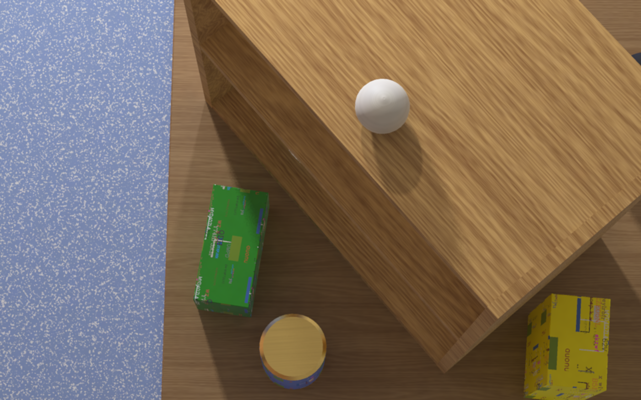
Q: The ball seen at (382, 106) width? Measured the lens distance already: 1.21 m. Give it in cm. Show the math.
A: Depth: about 121.0 cm (given)
Opposite edges: (363, 87), (401, 125)
Apparent size = sqrt((401 - 363)^2 + (125 - 87)^2) = 54 px
Focal length: about 1400 px
Actual size = depth * apparent size / focal length = 121.0 * 54 / 1400 = 4.7 cm
